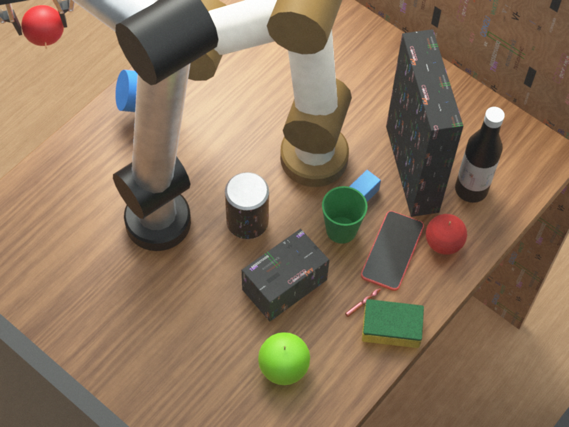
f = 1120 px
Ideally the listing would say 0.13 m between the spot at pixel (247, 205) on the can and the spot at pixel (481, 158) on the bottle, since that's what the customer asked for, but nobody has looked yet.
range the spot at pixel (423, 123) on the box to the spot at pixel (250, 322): 0.44 m
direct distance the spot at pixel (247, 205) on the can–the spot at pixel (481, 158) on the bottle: 0.4 m
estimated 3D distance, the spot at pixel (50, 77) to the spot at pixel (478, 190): 1.67 m
